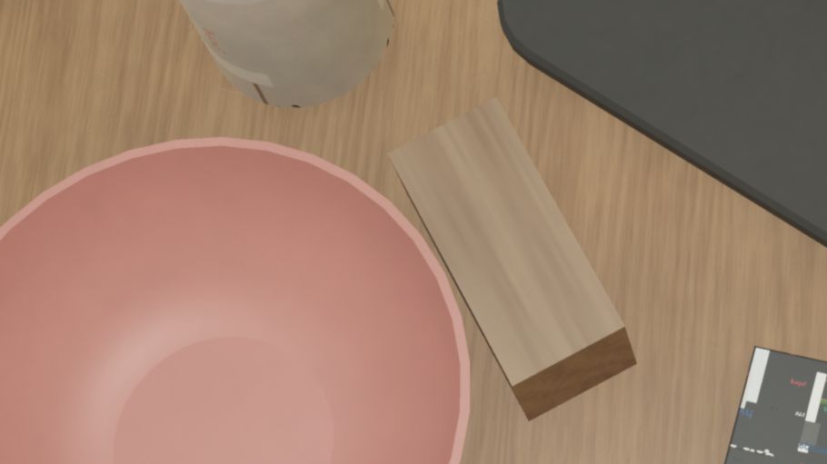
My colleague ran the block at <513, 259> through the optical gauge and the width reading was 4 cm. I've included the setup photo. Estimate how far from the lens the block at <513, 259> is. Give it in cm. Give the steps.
Actual size ≈ 4.0 cm (as stated)
Endpoints: (457, 288), (569, 228)
Size in pixels = √((569 - 457)² + (288 - 228)²) = 127 px
Focal length ≈ 2710 px
Depth = focal length · actual size / size in pixels = 2710 · 4.0 / 127 = 85.4 cm
